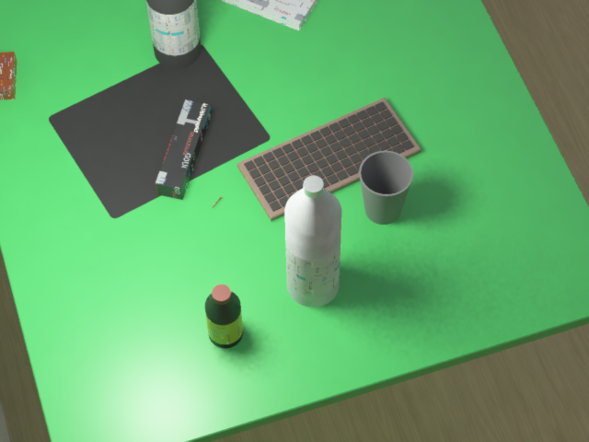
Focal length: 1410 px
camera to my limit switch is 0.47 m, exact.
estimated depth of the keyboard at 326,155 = 2.48 m
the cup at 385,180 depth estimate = 2.42 m
